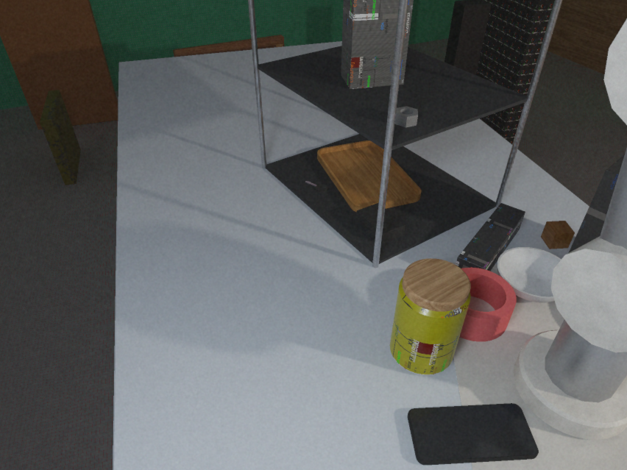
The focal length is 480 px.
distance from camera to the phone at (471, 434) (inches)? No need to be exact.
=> 22 inches
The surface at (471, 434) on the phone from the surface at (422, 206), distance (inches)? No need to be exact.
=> 18 inches
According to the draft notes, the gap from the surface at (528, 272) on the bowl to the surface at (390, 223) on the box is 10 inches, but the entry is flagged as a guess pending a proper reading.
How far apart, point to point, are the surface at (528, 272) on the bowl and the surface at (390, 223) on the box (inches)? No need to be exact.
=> 9 inches
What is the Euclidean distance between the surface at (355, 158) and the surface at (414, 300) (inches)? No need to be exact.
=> 22 inches
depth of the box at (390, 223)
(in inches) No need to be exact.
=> 33 inches
